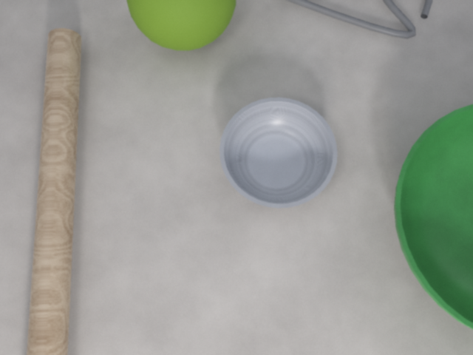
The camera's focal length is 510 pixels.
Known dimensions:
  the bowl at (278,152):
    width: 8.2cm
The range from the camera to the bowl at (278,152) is 38.1cm.
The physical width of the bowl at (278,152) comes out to 8.2cm.
